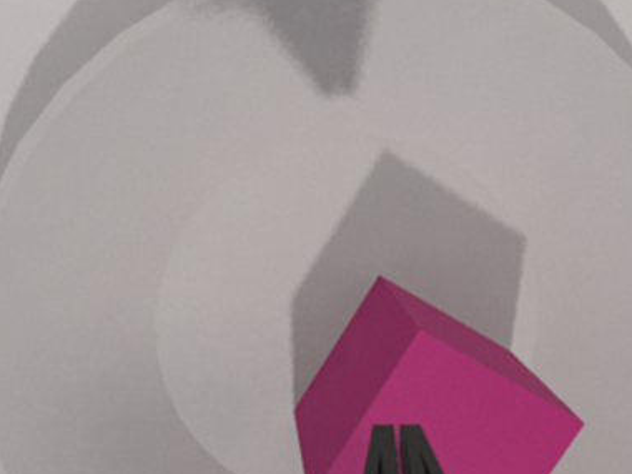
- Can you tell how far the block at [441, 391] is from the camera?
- about 0.149 meters
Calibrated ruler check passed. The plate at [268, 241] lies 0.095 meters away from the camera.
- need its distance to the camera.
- 0.095 meters
